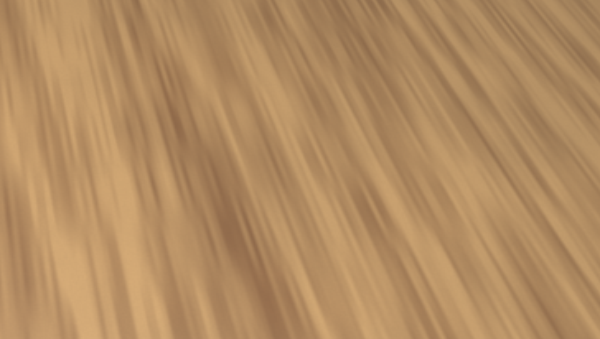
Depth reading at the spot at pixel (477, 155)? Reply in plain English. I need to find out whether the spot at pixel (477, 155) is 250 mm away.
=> I'd estimate 276 mm.
